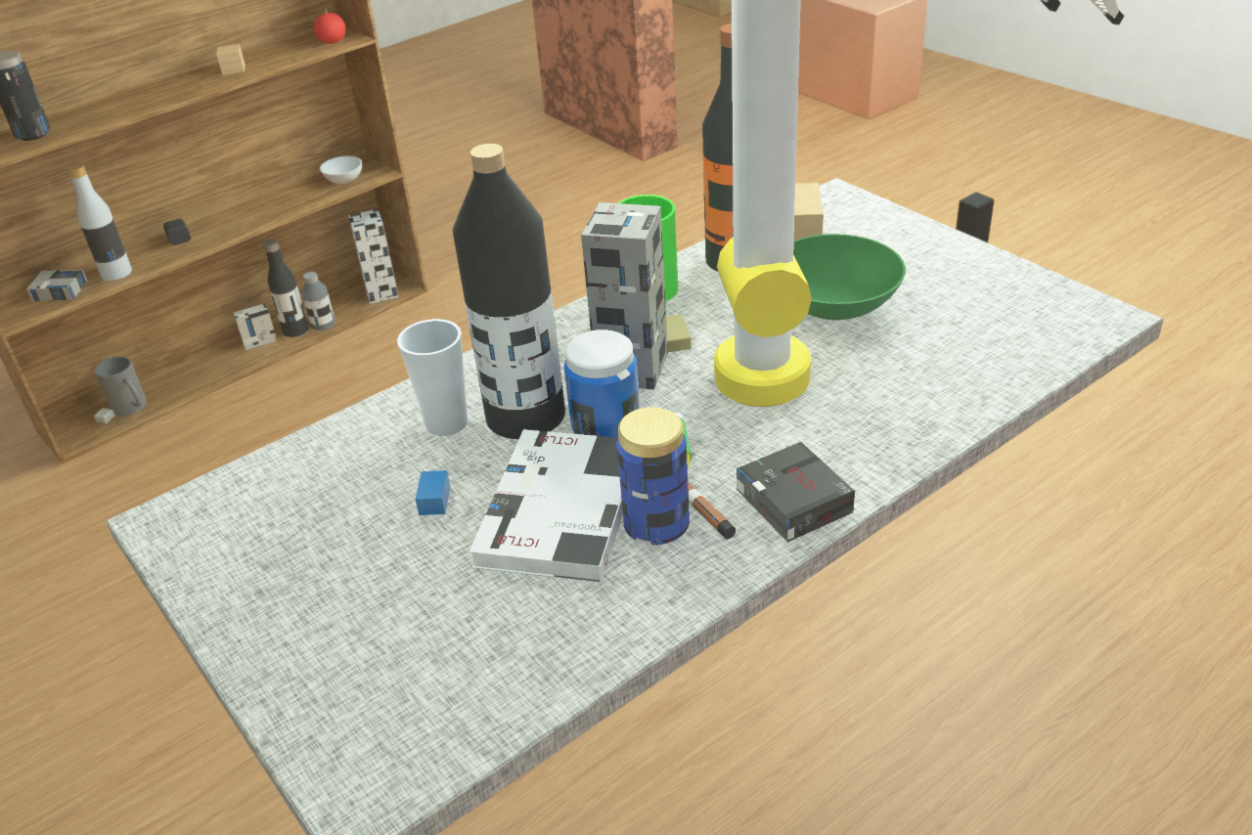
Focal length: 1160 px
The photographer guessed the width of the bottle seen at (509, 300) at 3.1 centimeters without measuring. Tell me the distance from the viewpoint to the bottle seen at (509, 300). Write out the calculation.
Real span ≈ 8.6 cm
Edge pixels: (464, 297), (550, 283)
Apparent span = √((550 − 464)² + (297 − 283)²) = 87 px
Depth = focal length × real span / apparent span = 1160 × 8.6 / 87 = 114.7 cm
